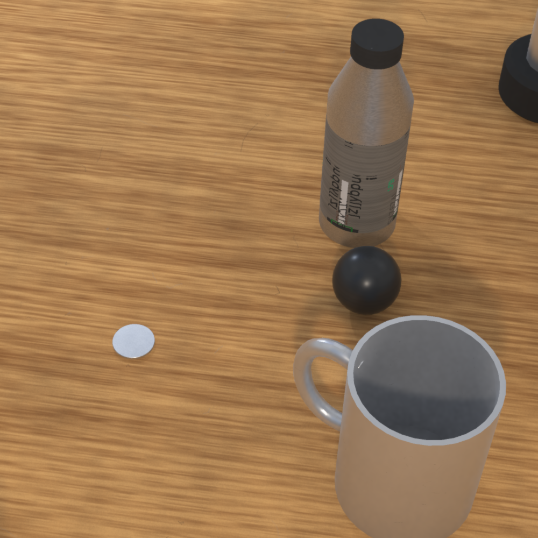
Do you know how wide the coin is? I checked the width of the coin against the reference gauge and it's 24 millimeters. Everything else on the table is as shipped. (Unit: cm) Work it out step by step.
Real size: about 2.4 cm, as given
No estimate is needed, so the answer is 2.4 cm.
